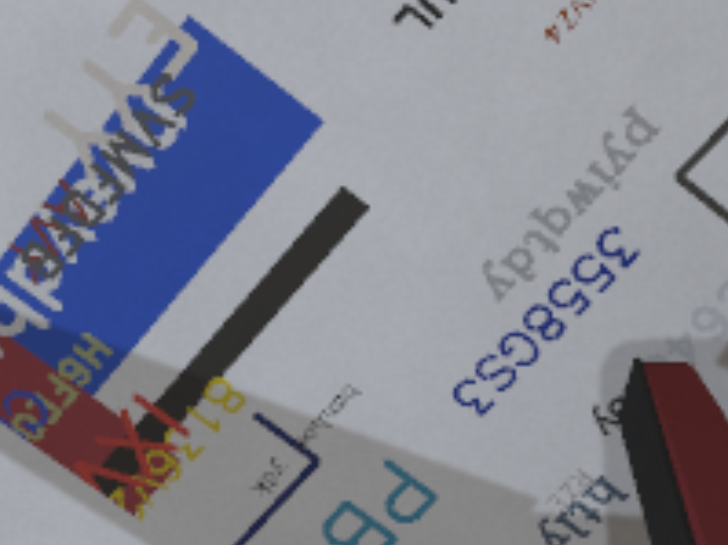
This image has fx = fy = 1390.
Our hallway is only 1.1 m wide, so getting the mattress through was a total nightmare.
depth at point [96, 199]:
0.15 m.
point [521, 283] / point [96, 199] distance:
0.05 m.
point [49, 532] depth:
0.17 m.
